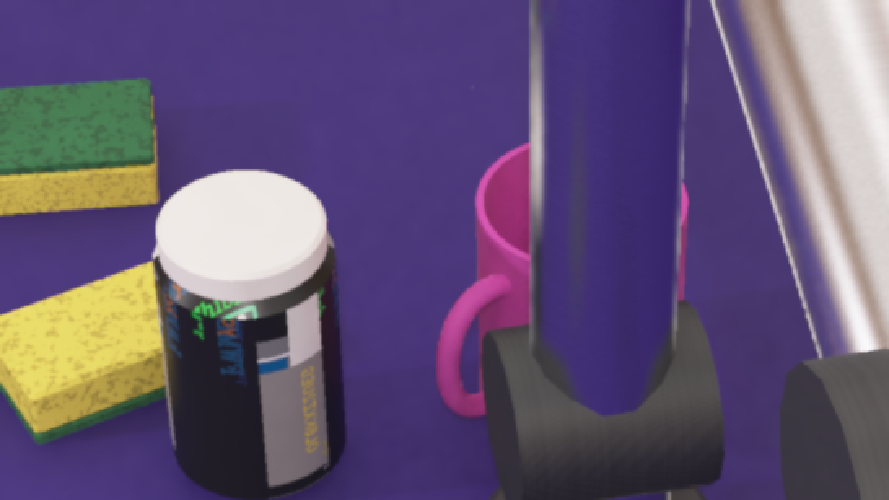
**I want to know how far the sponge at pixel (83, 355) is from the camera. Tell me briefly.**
Roughly 1.35 m from the viewpoint.

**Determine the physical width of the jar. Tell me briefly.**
Maybe 0.07 m.

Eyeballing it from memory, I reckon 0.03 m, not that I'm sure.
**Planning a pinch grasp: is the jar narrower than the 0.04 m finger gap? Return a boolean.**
false

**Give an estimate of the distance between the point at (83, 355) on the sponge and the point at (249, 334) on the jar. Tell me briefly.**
0.13 m

